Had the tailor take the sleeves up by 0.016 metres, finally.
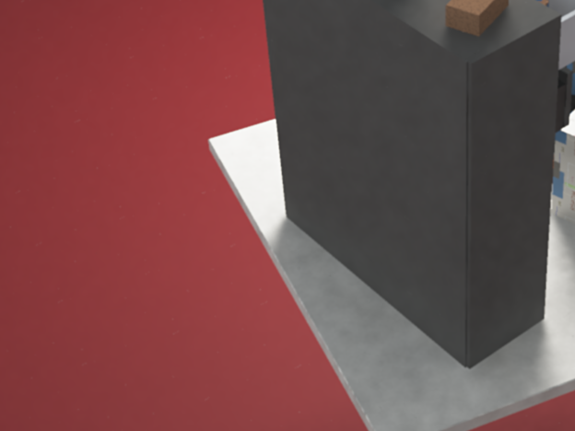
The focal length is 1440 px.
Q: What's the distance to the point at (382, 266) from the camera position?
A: That's 2.51 metres.
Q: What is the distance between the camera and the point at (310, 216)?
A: I'd estimate 2.66 metres.
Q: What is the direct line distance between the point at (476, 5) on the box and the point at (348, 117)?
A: 0.39 metres or so.
